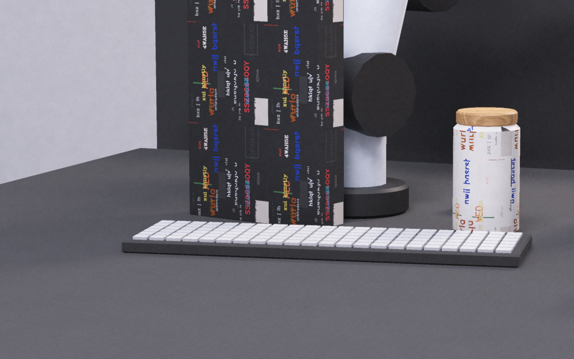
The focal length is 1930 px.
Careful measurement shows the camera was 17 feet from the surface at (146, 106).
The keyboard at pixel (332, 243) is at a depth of 6 feet.
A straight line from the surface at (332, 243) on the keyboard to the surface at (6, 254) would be 1 foot long.
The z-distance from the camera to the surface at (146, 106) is 17 feet.
